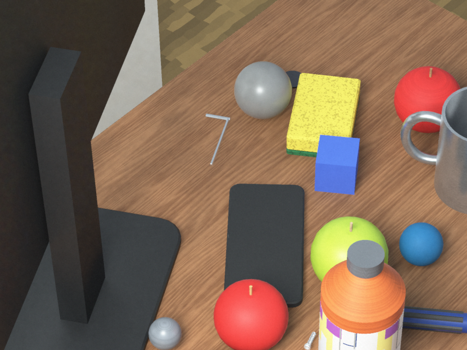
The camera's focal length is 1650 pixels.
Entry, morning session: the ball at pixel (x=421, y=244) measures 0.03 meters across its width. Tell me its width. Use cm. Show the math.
Physical size ~ 3.0 cm (from the question)
No estimate is needed, so the answer is 3.0 cm.
